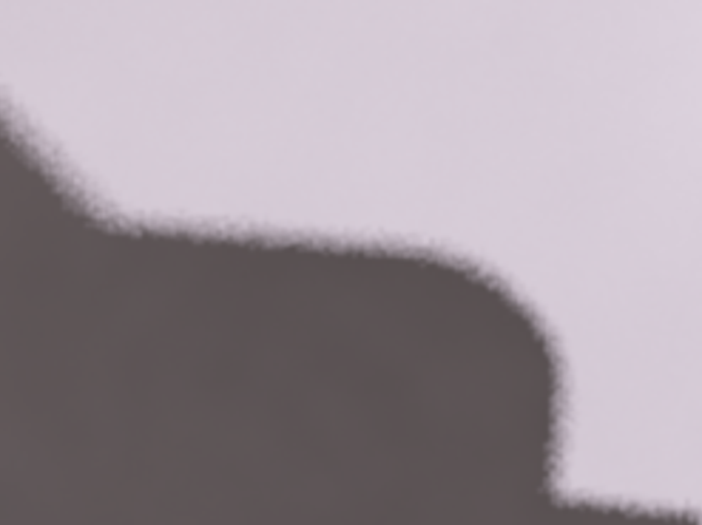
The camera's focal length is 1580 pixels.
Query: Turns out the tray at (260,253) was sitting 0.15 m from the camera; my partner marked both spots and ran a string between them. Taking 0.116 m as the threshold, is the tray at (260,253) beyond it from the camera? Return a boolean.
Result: true
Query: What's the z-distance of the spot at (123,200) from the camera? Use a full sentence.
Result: The range from the camera to the spot at (123,200) is 0.151 m.
